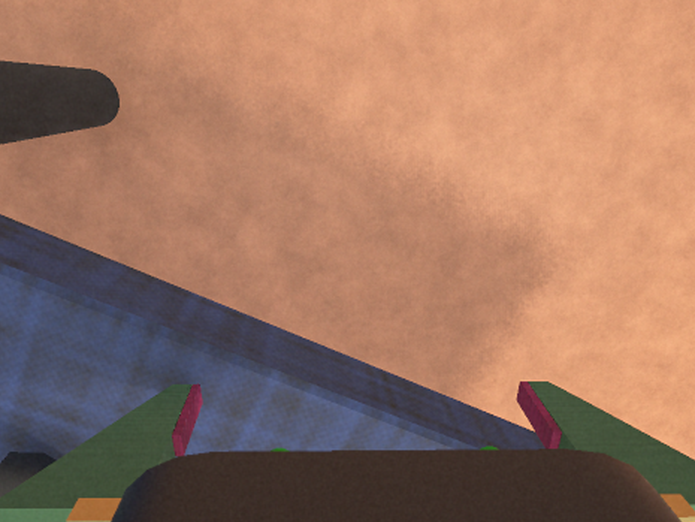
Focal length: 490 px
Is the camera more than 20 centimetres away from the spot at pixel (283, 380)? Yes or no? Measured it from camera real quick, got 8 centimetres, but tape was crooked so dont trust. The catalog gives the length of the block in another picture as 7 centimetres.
No.
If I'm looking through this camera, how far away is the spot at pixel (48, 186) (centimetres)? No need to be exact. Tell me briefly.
87 centimetres.
